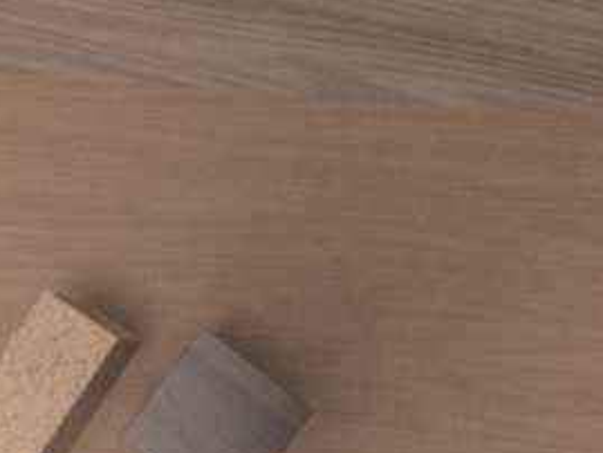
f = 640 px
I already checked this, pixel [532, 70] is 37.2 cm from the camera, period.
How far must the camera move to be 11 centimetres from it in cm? 26.2 centimetres
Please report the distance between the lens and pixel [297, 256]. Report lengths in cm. 33.8 centimetres
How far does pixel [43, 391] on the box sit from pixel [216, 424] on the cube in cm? 7.5 centimetres
